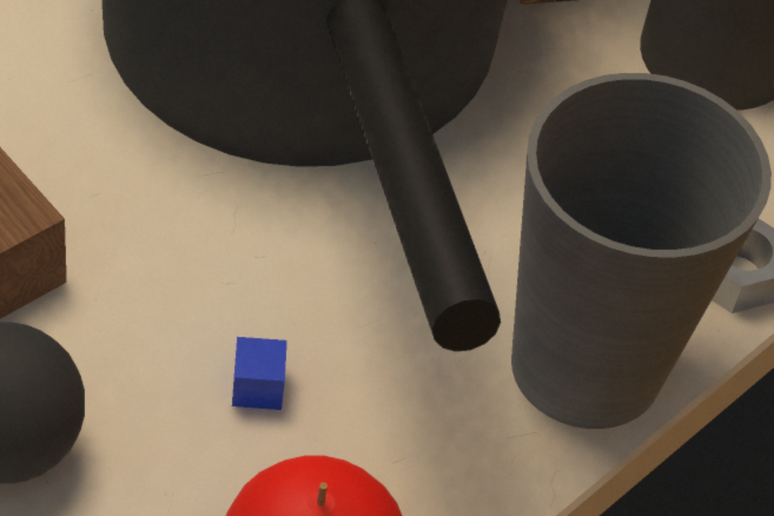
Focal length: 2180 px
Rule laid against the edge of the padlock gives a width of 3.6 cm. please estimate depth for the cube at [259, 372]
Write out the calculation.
Physical size ≈ 1.8 cm
Opposite edges: (235, 371), (284, 375)
Apparent size = √((284 - 235)² + (375 - 371)²) = 49 px
Distance from the camera = focal length · physical size / apparent size = 2180 · 1.8 / 49 = 80.1 cm
